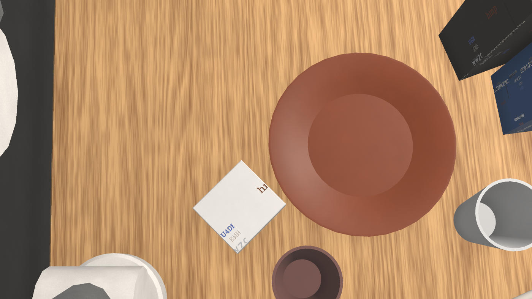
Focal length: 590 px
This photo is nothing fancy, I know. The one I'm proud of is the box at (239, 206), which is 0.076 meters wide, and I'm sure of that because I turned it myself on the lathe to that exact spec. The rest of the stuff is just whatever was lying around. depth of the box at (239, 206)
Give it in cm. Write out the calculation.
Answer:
Actual size = 7.6 cm, as given
Opposite edges: (215, 230), (263, 182)
Apparent size = sqrt((263 - 215)^2 + (230 - 182)^2) = 68 px
Depth = focal length * actual size / apparent size = 590 * 7.6 / 68 = 65.9 cm
